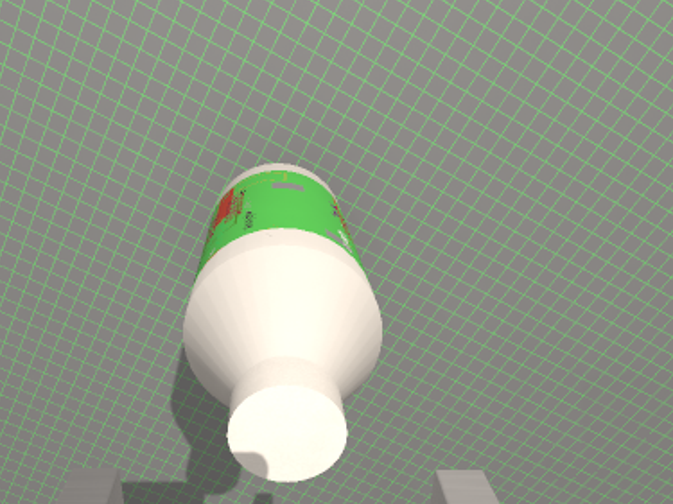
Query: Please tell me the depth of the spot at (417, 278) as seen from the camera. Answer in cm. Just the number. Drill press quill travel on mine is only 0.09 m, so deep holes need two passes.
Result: 31.6
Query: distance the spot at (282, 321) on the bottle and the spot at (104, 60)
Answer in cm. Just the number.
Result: 16.9
